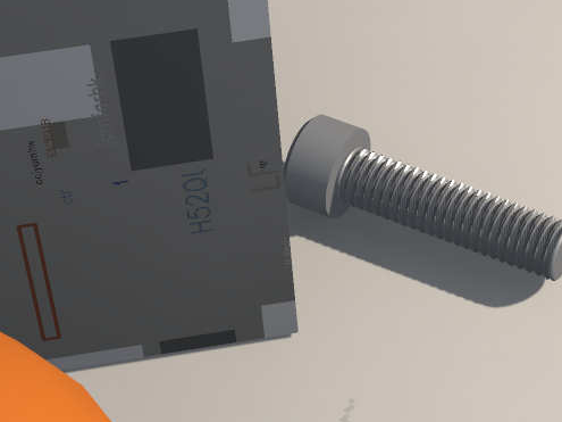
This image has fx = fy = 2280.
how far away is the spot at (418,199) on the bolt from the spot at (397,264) about 10 millimetres
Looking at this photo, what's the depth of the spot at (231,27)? about 248 millimetres
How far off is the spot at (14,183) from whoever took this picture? about 261 millimetres
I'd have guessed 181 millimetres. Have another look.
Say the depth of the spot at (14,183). about 261 millimetres
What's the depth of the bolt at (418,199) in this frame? about 290 millimetres
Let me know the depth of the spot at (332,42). about 324 millimetres
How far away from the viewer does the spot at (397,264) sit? about 295 millimetres
